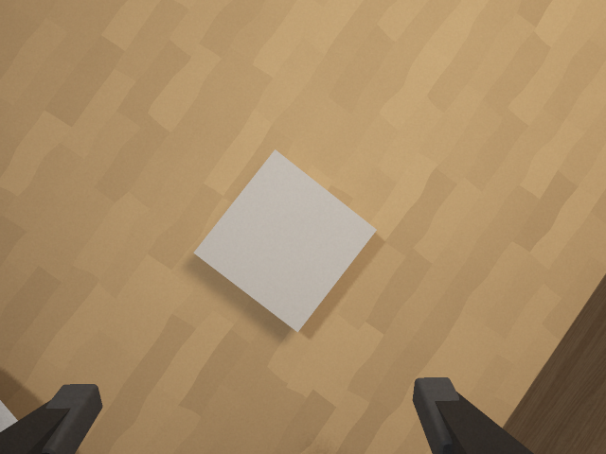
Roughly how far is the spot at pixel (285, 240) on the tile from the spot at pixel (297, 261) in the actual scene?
1.1 cm.
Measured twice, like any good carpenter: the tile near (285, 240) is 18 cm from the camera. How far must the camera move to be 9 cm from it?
9 cm.
